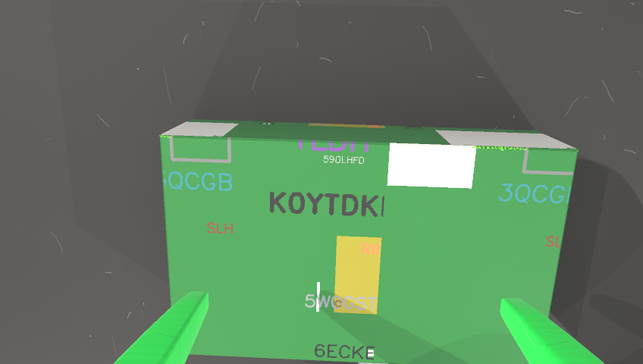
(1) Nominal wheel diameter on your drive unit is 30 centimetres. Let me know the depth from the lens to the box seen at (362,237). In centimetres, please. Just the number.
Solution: 21
